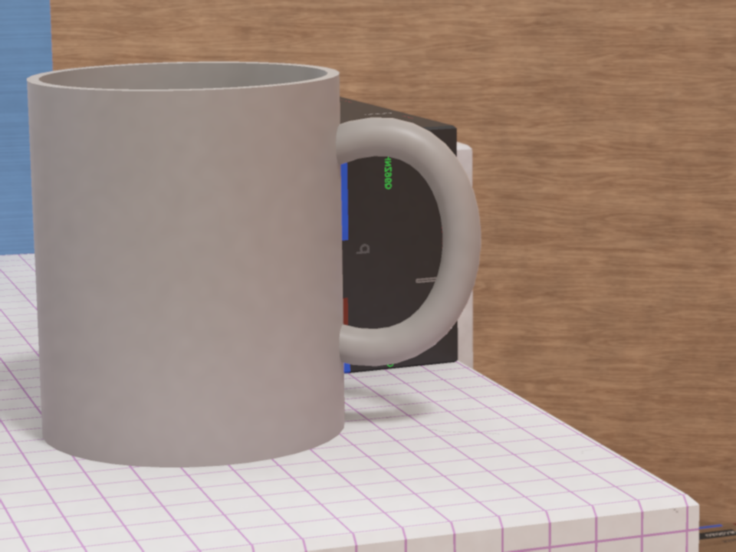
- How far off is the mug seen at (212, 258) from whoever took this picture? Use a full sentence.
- The z-distance from the camera to the mug seen at (212, 258) is 51 cm.
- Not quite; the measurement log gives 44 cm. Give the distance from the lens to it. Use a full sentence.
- The depth of the mug seen at (212, 258) is 44 cm.
